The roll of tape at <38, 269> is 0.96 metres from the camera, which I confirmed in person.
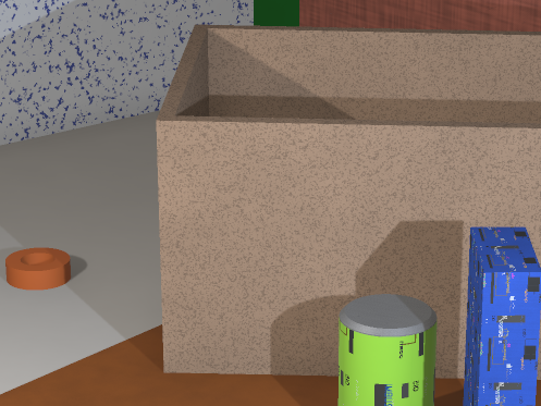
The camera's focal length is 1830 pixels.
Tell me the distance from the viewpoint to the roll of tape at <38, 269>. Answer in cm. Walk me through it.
Depth = 96.0 cm, as given
Answer: 96.0 cm
